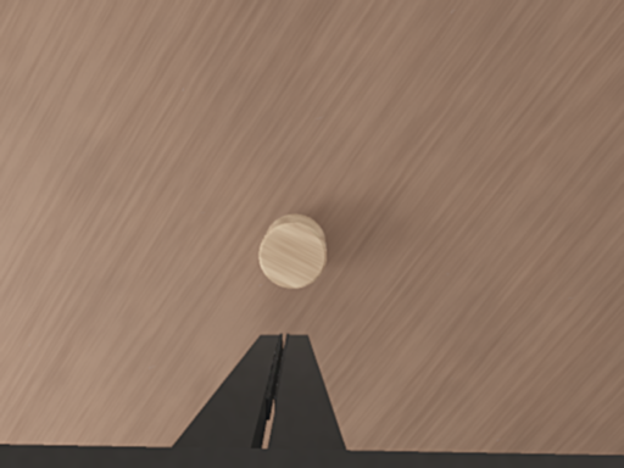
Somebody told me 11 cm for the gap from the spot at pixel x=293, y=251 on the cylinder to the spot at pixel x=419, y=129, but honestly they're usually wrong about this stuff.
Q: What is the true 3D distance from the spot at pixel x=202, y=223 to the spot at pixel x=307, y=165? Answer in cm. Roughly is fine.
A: 7 cm.
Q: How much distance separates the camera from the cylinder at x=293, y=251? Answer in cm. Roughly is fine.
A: 23 cm.
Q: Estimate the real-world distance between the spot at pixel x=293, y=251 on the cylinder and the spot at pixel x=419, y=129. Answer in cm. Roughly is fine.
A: 10 cm.
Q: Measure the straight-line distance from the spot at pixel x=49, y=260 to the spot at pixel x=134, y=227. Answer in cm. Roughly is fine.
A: 6 cm.
